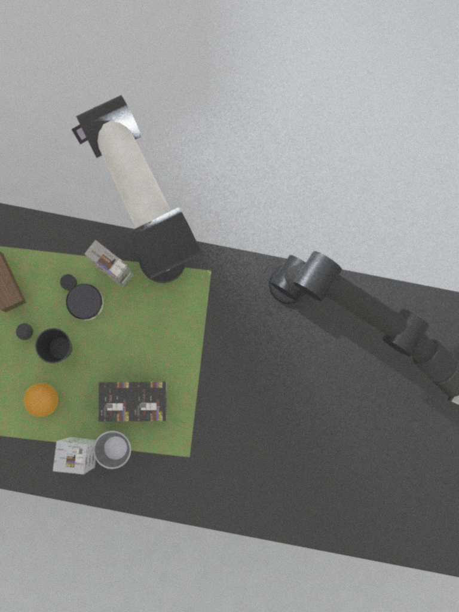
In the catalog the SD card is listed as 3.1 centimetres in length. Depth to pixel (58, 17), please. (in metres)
The camera sees pixel (58, 17) at a depth of 3.09 meters.
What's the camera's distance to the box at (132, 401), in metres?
The camera sees the box at (132, 401) at a depth of 2.11 meters.
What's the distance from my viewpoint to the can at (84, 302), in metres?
The can at (84, 302) is at a depth of 2.16 meters.
